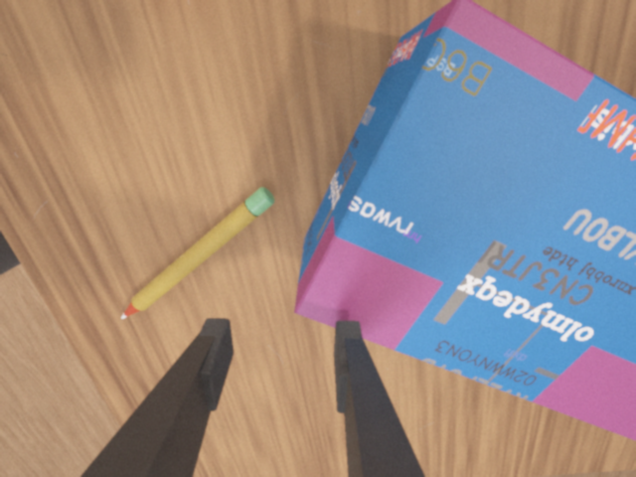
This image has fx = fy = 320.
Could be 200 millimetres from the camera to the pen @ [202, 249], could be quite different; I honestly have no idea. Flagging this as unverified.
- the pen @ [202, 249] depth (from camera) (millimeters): 164
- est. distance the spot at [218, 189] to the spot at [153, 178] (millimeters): 32
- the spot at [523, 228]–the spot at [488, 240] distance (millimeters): 11
